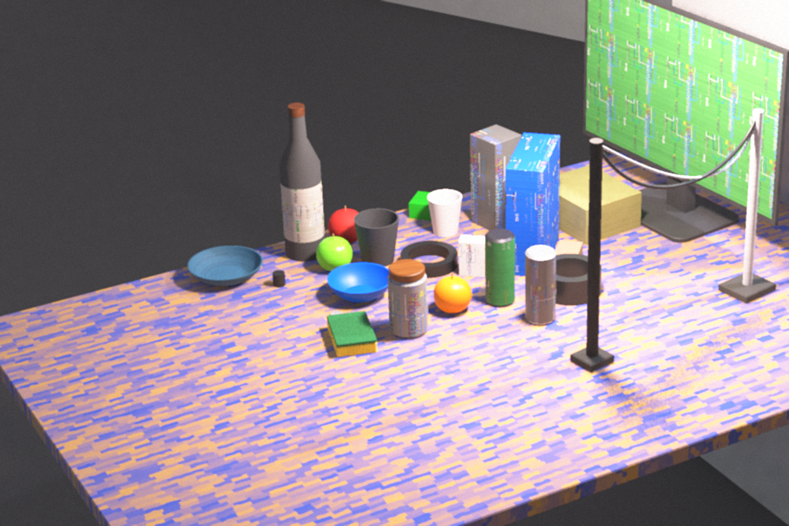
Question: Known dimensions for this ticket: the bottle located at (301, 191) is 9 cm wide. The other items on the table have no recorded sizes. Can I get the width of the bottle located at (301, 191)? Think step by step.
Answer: Physical span = 9.0 cm (given)
There's nothing to calculate: the width is 9.0 cm.
